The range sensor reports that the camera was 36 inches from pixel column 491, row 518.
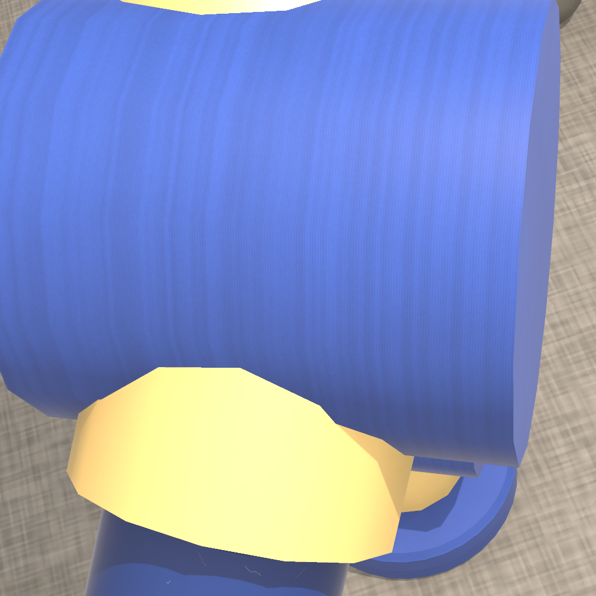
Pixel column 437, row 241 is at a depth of 11.7 inches.
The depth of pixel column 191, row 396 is 13 inches.
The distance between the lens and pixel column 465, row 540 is 35.8 inches.
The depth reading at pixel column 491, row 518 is 36 inches.
